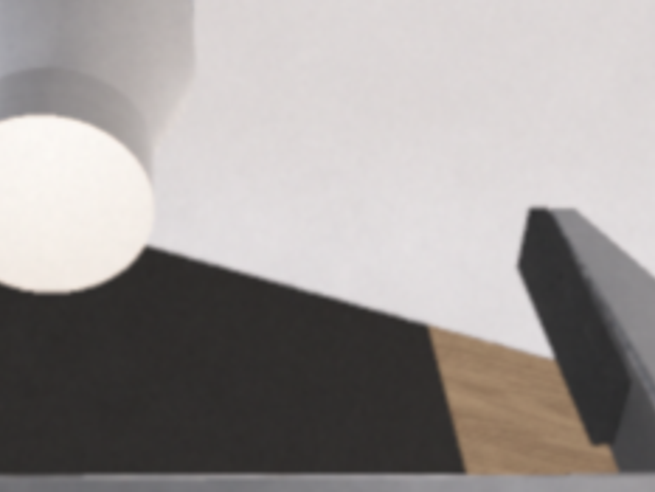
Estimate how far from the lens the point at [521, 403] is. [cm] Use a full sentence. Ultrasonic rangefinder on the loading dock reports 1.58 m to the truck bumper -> The camera depth at the point at [521, 403] is 133.6 cm.
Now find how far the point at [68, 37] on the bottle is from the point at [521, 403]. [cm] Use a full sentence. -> Taking depth into account, the point at [68, 37] on the bottle and the point at [521, 403] are 119.9 cm apart.
